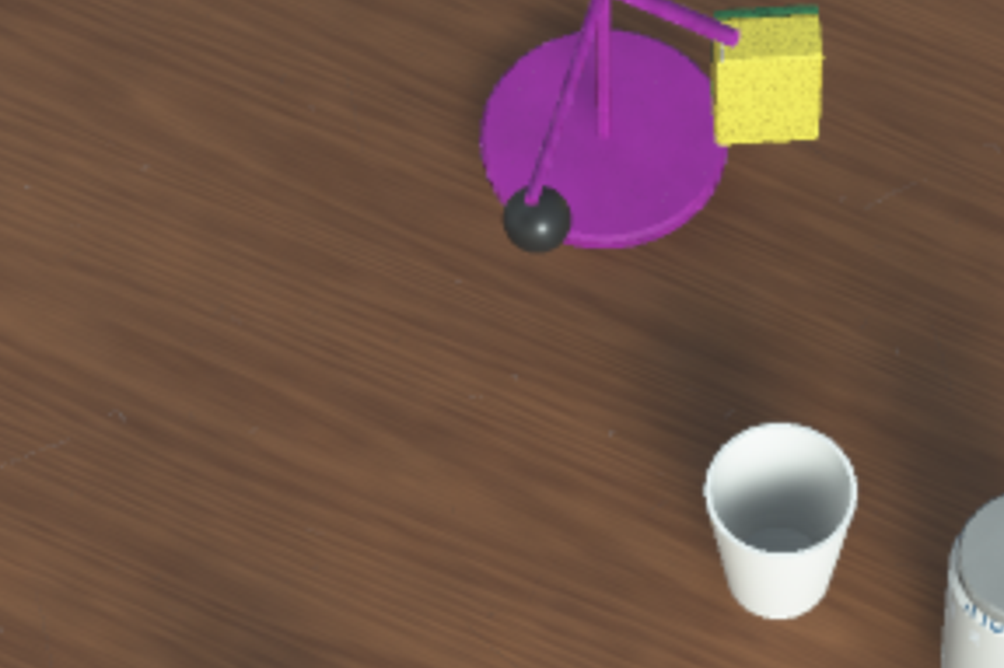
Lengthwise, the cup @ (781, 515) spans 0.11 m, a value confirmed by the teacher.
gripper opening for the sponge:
0.06 m
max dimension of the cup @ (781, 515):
0.11 m
